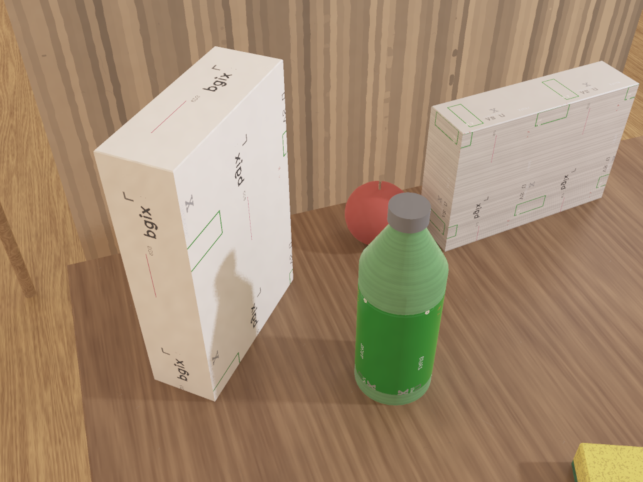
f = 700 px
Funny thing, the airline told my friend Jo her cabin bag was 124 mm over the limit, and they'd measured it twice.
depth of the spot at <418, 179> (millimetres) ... 1224
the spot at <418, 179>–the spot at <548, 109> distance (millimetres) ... 556
